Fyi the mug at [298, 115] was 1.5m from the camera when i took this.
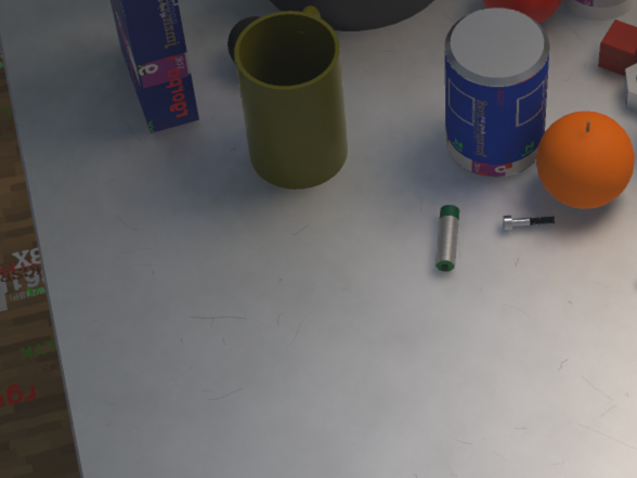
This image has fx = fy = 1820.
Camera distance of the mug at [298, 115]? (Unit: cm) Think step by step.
Distance from the camera ~ 150.0 cm, as given
So the depth is 150.0 cm.
